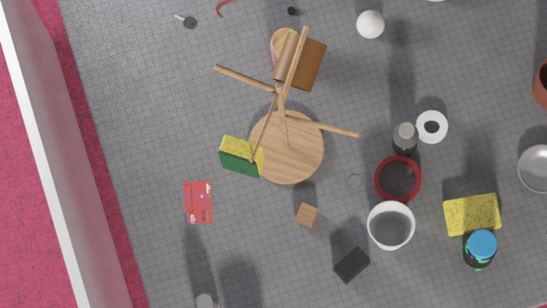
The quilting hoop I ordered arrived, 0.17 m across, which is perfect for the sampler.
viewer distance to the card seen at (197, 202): 3.14 m
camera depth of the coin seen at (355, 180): 3.15 m
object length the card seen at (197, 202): 0.08 m
